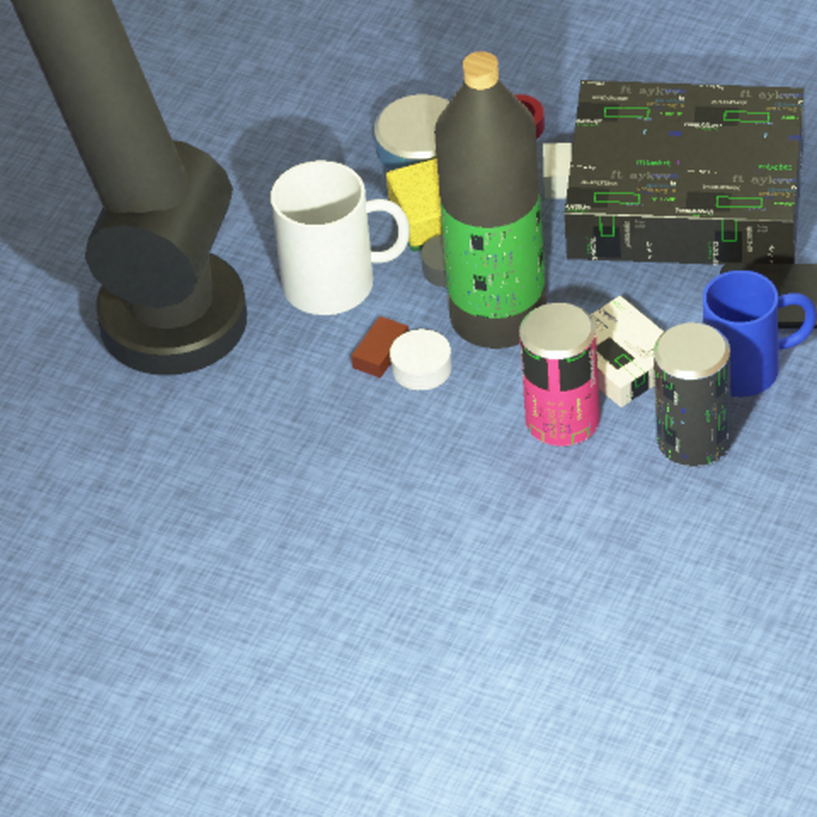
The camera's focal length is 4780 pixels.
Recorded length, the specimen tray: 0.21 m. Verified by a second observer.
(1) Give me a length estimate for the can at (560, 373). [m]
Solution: 0.13 m
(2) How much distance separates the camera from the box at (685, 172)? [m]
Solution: 4.34 m
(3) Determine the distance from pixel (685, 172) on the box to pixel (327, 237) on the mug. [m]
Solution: 0.34 m
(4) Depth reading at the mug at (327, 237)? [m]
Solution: 4.24 m
